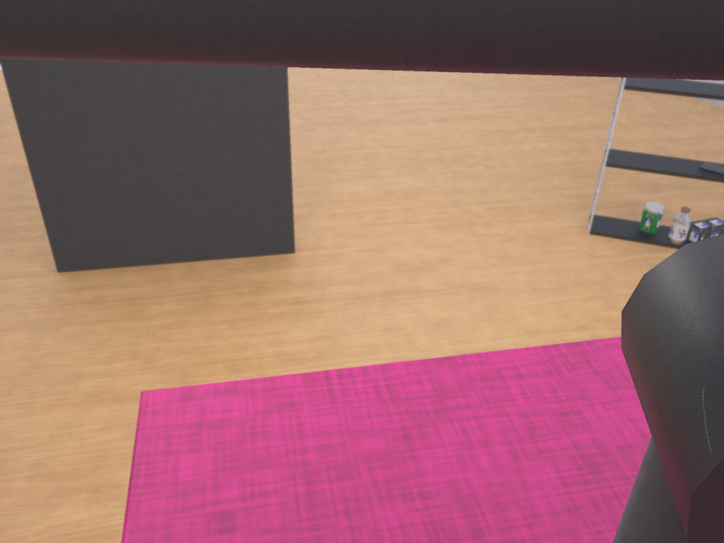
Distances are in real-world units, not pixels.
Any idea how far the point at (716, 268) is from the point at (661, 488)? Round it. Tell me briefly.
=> Approximately 2 inches.
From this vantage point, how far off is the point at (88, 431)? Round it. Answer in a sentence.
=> The point at (88, 431) sits about 61 inches away.
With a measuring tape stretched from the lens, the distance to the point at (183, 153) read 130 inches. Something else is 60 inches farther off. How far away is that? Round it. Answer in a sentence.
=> That comes to 190 inches.
